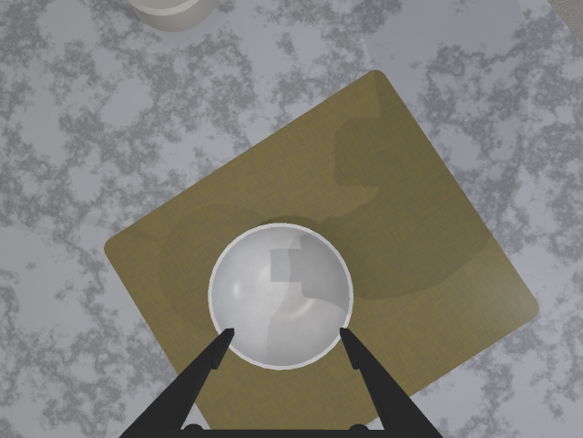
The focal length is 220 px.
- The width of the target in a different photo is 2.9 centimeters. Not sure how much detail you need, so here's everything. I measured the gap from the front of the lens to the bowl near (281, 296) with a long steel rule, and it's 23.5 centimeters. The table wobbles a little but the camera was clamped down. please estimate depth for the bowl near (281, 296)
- 23.5 centimeters
